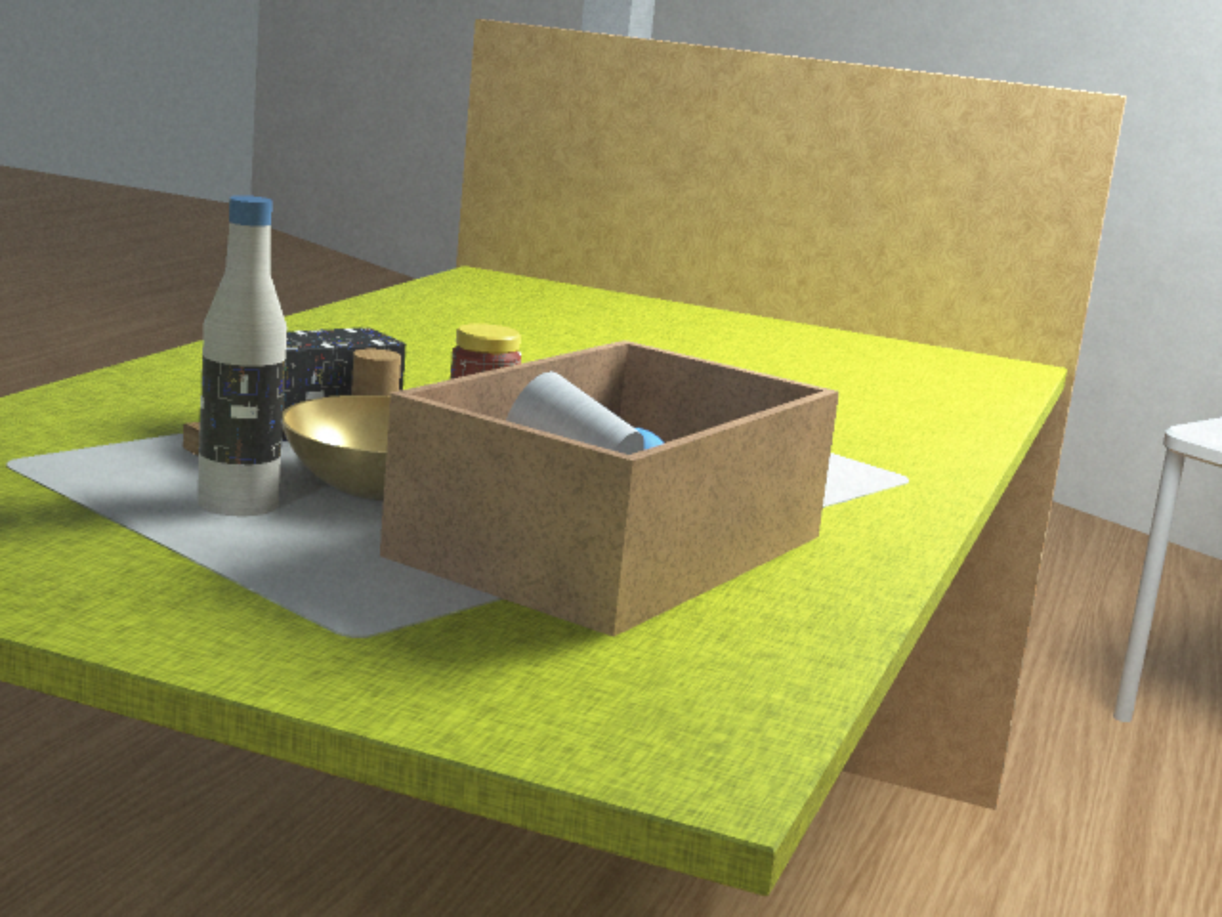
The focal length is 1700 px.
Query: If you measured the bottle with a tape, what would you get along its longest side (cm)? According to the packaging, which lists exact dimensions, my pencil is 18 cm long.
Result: 23 cm
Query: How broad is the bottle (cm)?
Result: 6 cm
